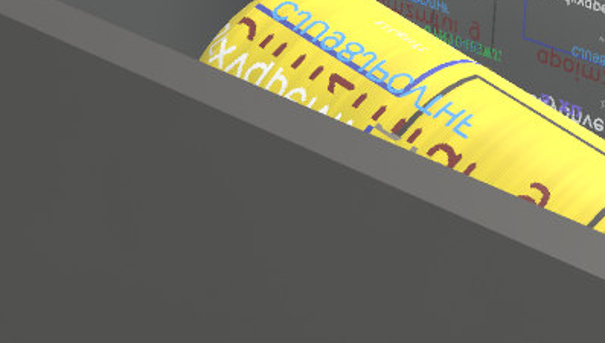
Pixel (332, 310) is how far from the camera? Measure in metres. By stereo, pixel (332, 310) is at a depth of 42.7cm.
0.427 m.
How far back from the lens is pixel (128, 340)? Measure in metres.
Approximately 0.48 m.
